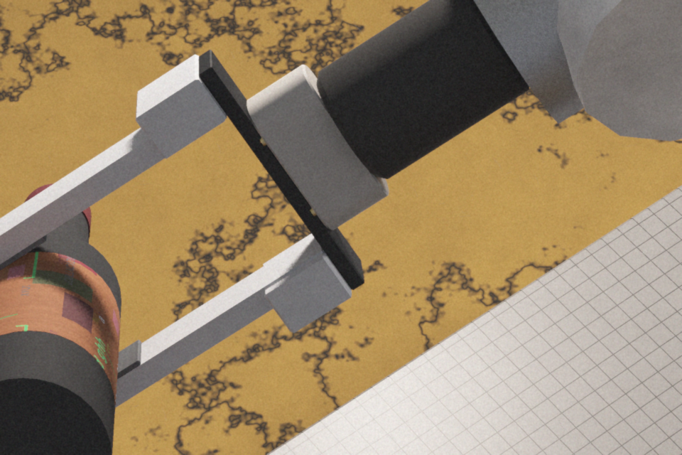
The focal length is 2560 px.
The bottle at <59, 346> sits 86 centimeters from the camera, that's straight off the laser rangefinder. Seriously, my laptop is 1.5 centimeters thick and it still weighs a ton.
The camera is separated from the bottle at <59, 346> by 86 centimeters.
